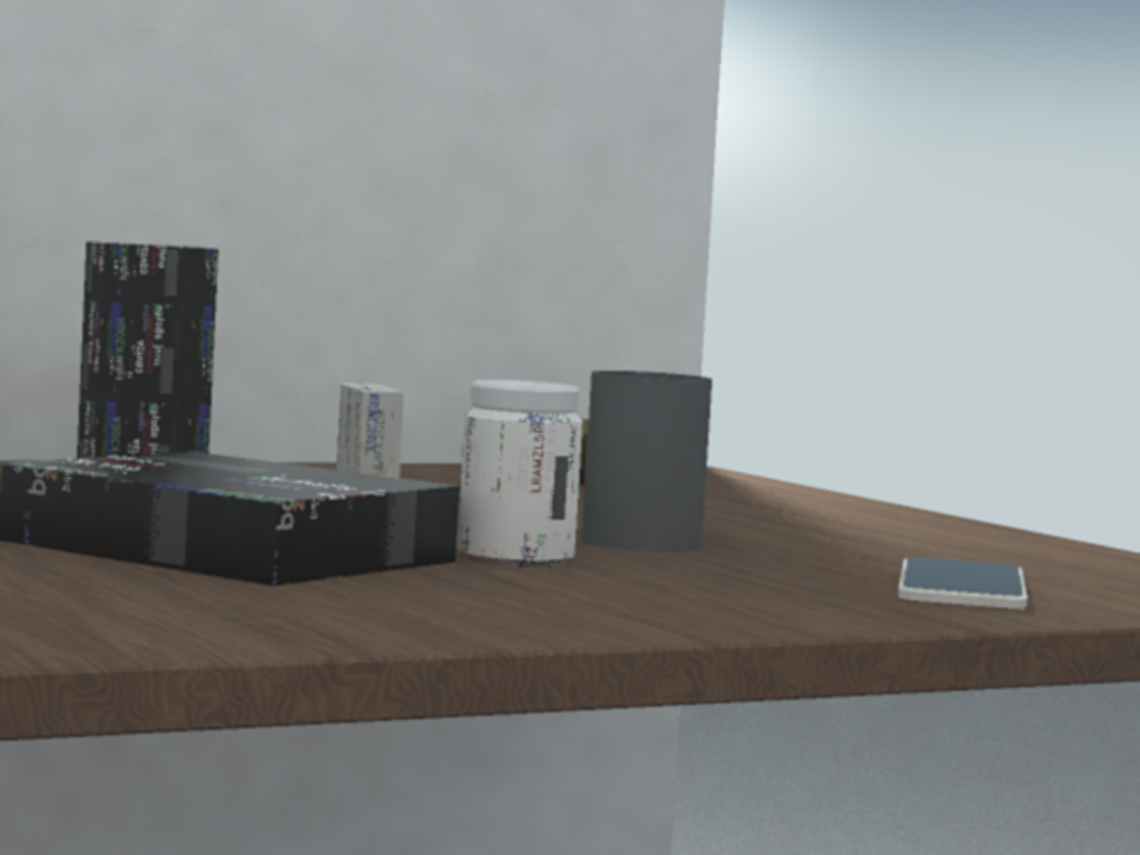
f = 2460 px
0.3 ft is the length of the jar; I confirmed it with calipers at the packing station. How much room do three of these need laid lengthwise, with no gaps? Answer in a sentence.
That comes to 0.9 ft.
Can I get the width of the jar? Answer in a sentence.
In reality, the jar is 0.2 ft wide.
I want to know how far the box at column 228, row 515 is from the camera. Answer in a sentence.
In camera coordinates, the box at column 228, row 515 has a depth of 3.7 ft.
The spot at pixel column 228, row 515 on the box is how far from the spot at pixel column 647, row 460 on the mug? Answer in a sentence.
From the spot at pixel column 647, row 460 on the mug to the spot at pixel column 228, row 515 on the box it is 0.9 ft.
